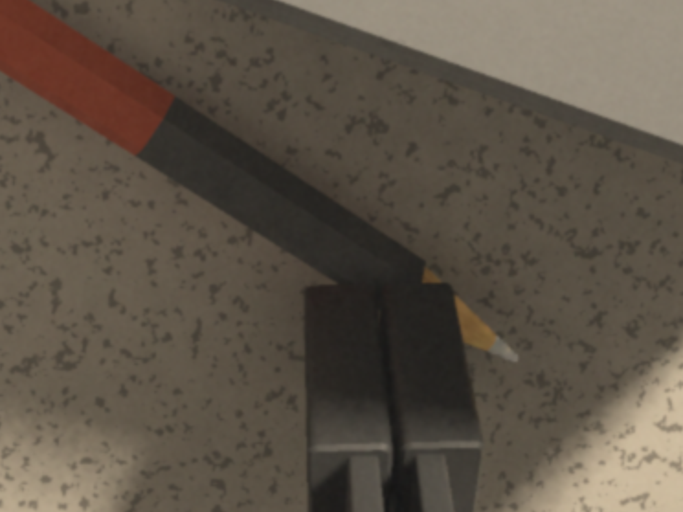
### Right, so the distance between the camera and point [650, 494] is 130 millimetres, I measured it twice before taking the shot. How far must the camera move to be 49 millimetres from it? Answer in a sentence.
It works out to 81 millimetres.

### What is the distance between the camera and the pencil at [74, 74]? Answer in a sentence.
The camera depth at the pencil at [74, 74] is 95 millimetres.

